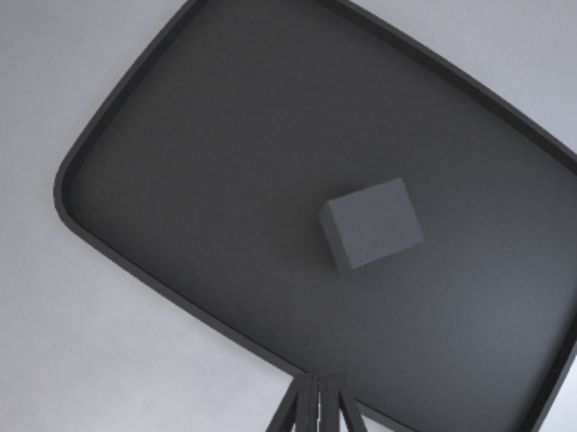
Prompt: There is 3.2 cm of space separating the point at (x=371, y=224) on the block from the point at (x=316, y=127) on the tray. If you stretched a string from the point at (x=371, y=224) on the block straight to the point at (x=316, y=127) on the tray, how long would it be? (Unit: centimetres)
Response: 3.2 centimeters

